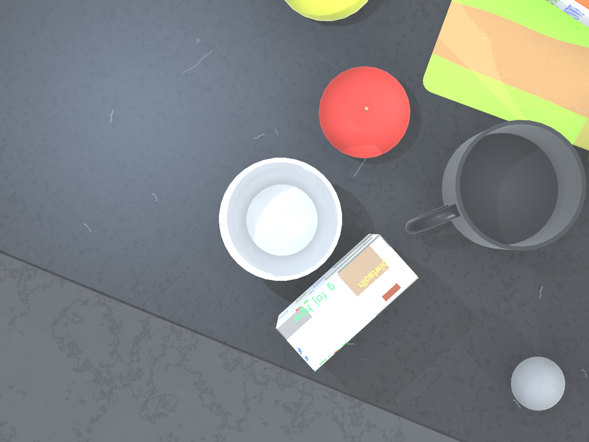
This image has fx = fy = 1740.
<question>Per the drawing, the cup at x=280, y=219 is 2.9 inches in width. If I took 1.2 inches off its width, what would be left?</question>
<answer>It works out to 1.7 inches.</answer>
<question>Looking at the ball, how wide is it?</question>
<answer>1.3 inches</answer>
